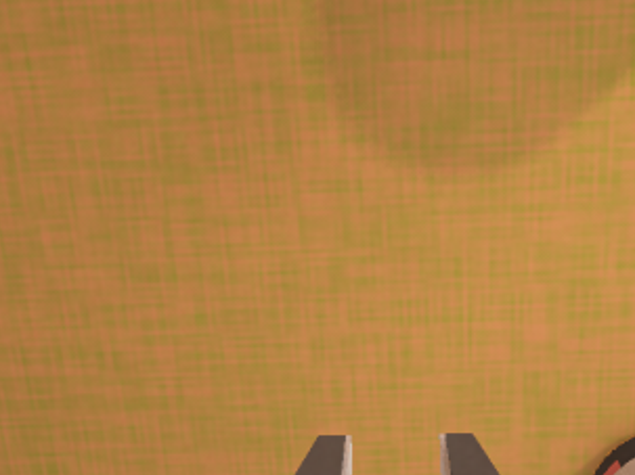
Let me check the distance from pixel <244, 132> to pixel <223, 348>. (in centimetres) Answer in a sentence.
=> The Euclidean distance from pixel <244, 132> to pixel <223, 348> measures 9.1 cm.
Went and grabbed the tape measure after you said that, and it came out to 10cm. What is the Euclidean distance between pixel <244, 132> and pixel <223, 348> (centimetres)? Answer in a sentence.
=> The vector from pixel <244, 132> to pixel <223, 348> has a length of 10 cm.
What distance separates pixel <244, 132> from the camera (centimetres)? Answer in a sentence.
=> In camera coordinates, pixel <244, 132> has a depth of 31.7 cm.
